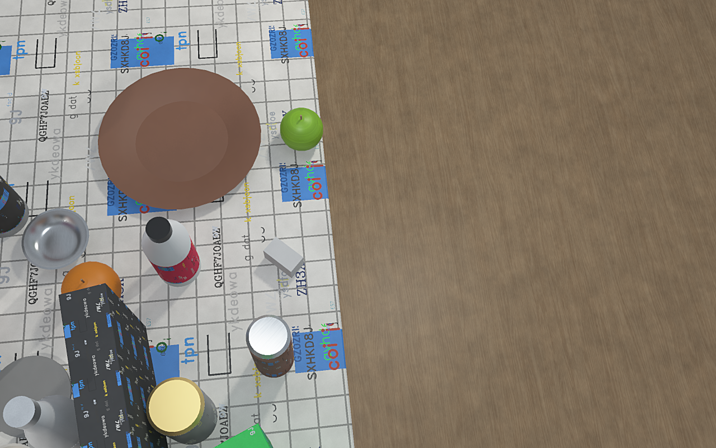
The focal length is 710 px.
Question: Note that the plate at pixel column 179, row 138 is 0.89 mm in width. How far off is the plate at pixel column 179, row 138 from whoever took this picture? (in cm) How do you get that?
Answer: 0.89 mm can't be right, so I'll go by the picture.
Actual size ≈ 23.8 cm
Edge pixels: (98, 138), (260, 138)
Apparent size = 260 - 98 = 162 px
Distance from the camera = focal length · actual size / apparent size = 710 · 23.8 / 162 = 104.3 cm
